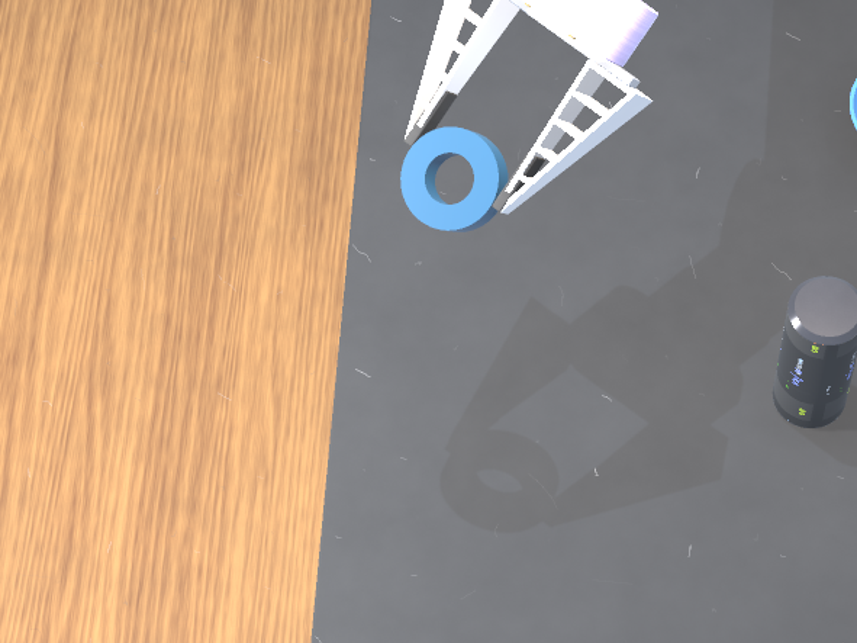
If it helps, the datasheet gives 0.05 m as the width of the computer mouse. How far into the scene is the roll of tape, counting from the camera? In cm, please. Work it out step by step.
Actual span ≈ 6.3 cm
Opposite edges: (403, 161), (496, 195)
Span in pixels = √((496 - 403)² + (195 - 161)²) = 99 px
Focal length ≈ 2610 px
Depth = focal length × actual span / span in pixels = 2610 × 6.3 / 99 = 166.1 cm
